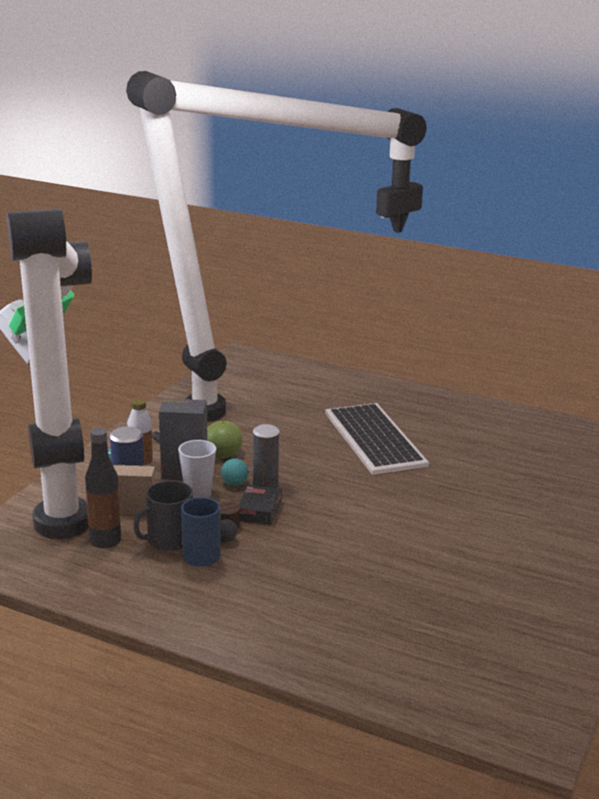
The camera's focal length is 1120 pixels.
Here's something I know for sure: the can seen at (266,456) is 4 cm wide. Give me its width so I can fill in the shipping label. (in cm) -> 4 cm.
